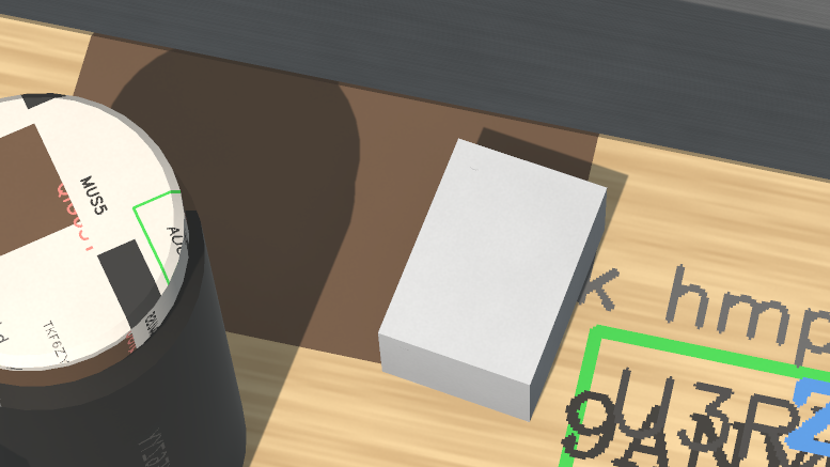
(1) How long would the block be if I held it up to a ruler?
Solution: 0.062 metres
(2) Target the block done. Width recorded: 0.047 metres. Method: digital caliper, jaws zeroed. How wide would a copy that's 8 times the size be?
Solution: 0.376 metres
